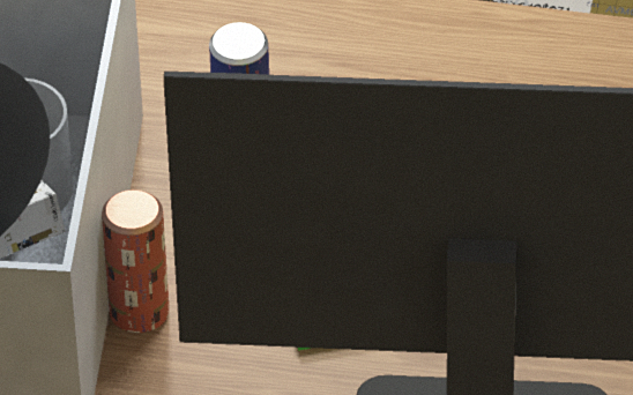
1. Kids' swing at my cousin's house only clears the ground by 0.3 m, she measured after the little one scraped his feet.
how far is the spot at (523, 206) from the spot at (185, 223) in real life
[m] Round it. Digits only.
0.3
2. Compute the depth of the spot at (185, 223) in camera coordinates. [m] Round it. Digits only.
3.5
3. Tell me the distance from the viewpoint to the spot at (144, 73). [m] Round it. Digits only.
4
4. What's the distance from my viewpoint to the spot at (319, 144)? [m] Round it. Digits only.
3.4
